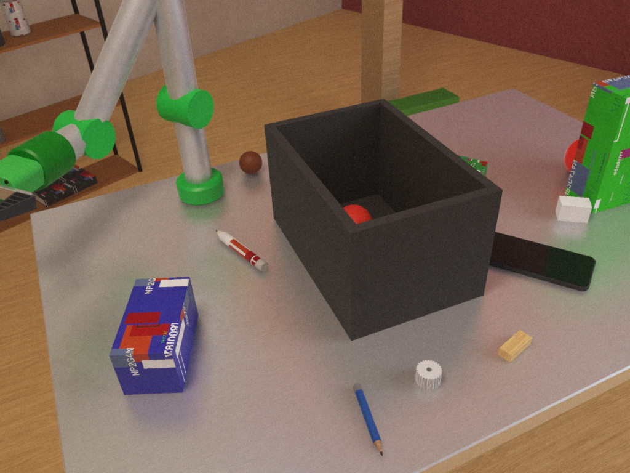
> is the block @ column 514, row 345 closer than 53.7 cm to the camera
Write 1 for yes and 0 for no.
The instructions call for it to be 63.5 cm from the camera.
0
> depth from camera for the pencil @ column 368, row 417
approx. 62.9 cm
